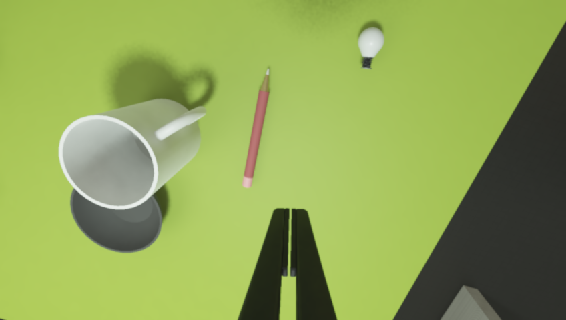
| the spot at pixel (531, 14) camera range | 11 inches |
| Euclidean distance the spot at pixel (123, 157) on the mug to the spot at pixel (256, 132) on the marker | 6.1 inches |
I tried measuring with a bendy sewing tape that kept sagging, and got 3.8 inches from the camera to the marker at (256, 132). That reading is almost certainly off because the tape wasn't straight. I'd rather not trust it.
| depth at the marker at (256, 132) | 12.7 inches |
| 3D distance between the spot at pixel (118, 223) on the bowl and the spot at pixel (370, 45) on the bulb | 15.3 inches |
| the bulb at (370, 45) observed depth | 10.8 inches |
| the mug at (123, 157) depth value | 12.4 inches |
